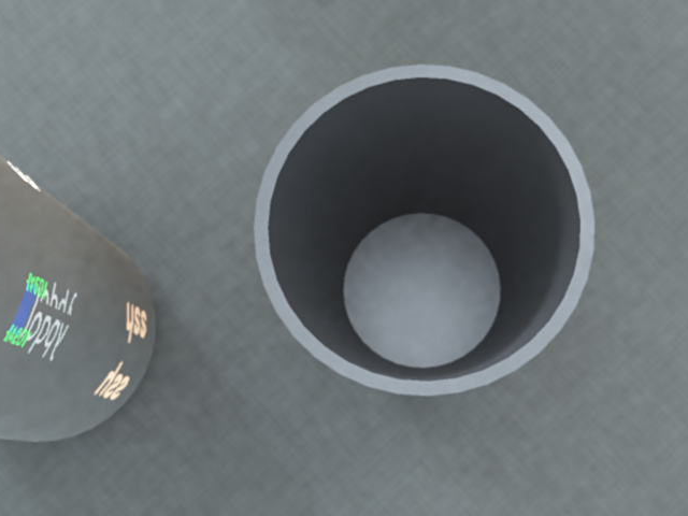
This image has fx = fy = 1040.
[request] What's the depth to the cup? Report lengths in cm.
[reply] 30.2 cm
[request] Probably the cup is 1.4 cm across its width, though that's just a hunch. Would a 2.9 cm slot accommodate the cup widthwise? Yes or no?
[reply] no
